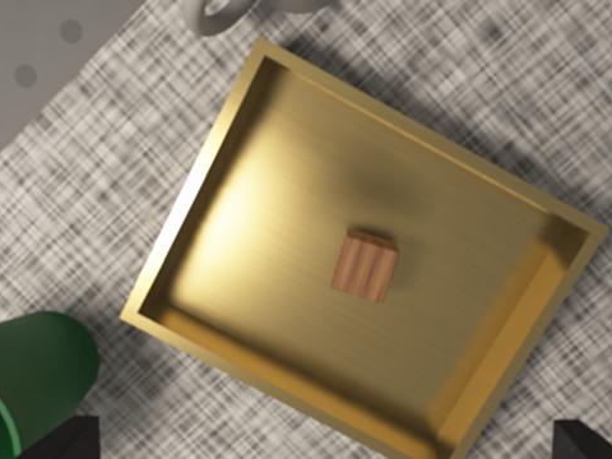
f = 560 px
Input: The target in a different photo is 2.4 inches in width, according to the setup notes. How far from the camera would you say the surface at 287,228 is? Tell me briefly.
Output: Relative to the camera, the surface at 287,228 sits at a depth of 13.1 inches.
